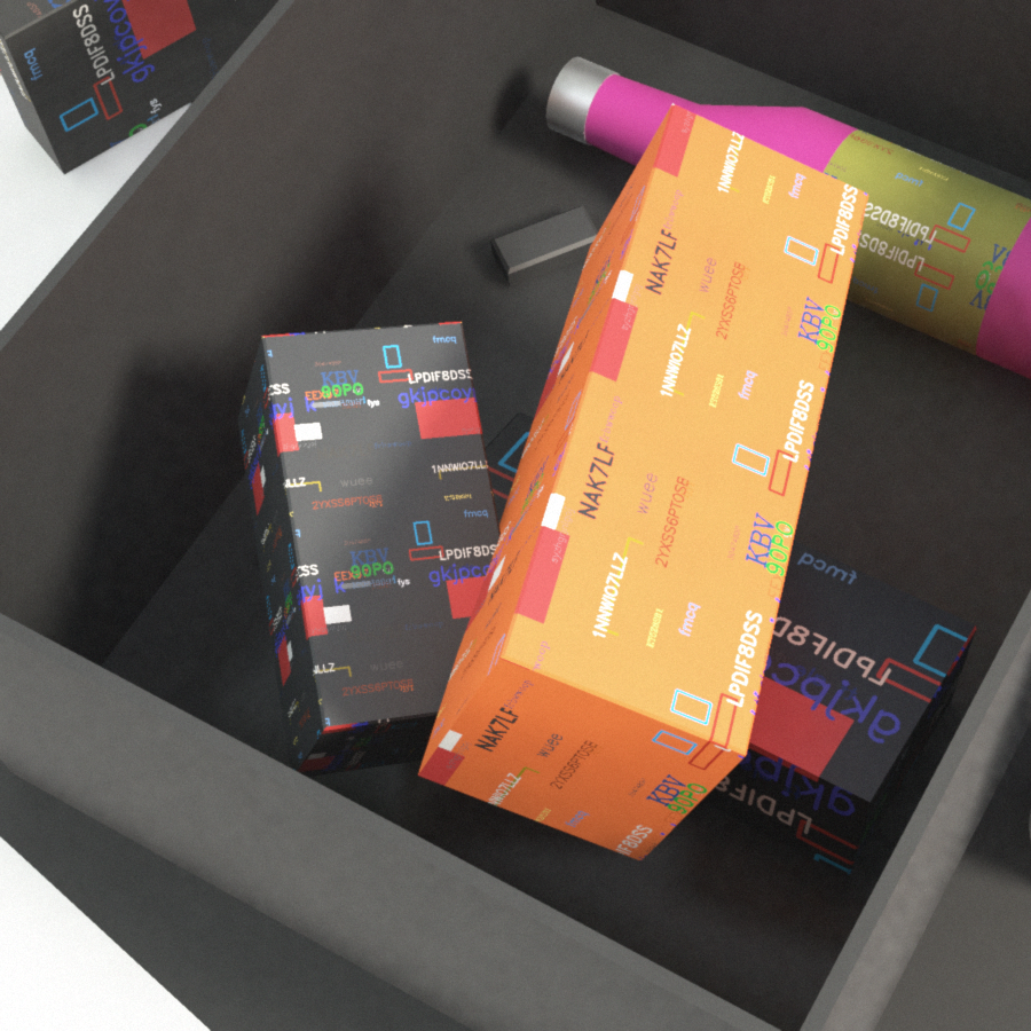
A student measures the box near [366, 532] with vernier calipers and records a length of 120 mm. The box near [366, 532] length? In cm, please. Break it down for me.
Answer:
True size ≈ 12.0 cm (from the question)
So the length is 12.0 cm.
